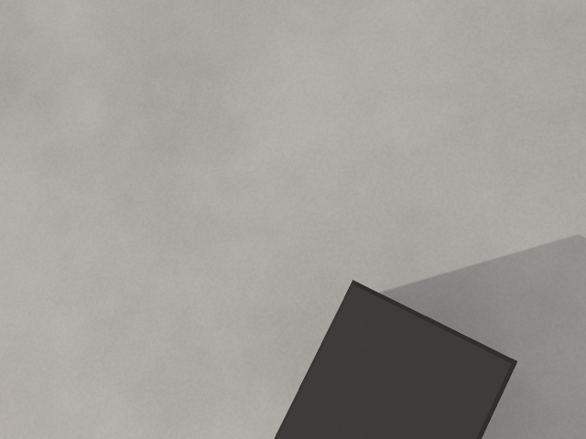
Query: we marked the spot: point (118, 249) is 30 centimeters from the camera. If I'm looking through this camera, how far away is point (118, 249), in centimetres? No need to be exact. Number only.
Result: 30
